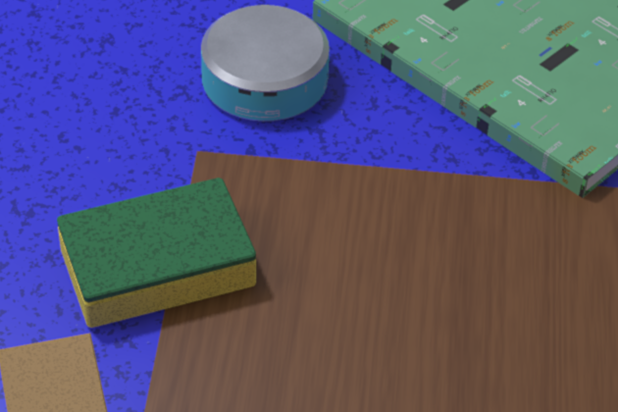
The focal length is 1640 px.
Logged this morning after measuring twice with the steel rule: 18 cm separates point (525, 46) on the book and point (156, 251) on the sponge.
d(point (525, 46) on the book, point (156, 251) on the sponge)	18 cm
